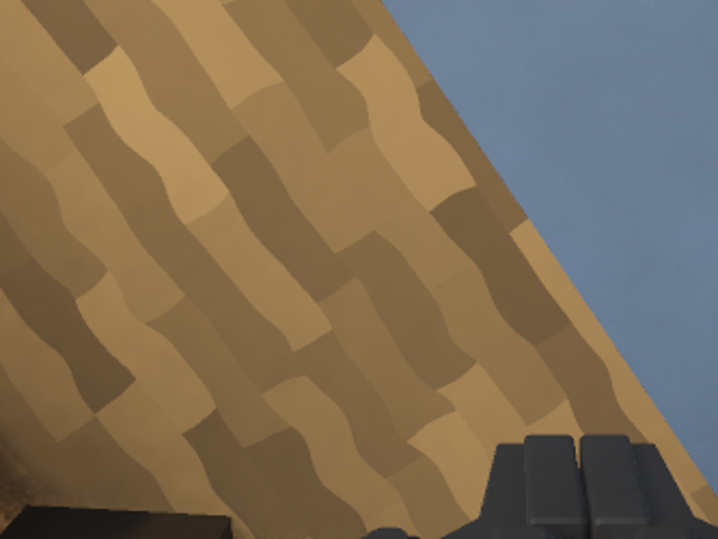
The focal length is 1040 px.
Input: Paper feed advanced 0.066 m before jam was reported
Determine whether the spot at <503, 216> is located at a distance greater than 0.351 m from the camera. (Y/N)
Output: N
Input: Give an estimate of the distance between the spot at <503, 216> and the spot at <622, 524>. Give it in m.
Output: 0.185 m
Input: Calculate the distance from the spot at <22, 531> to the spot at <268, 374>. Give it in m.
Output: 0.086 m
